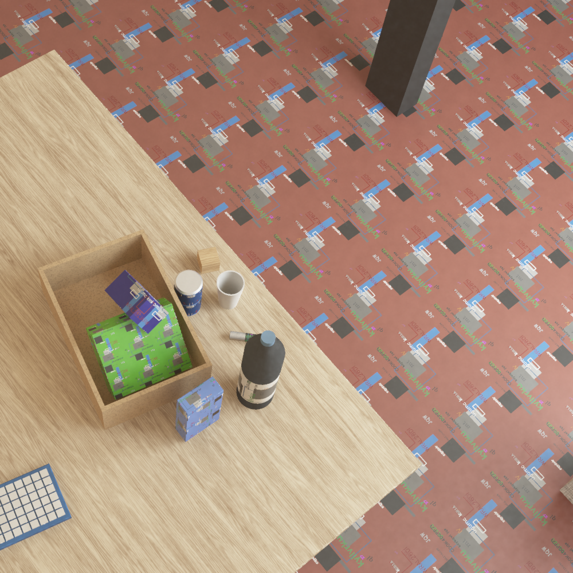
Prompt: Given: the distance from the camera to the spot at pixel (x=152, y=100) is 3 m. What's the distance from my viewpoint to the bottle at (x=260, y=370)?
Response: approximately 1.83 m

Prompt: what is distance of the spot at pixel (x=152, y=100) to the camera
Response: 3 m

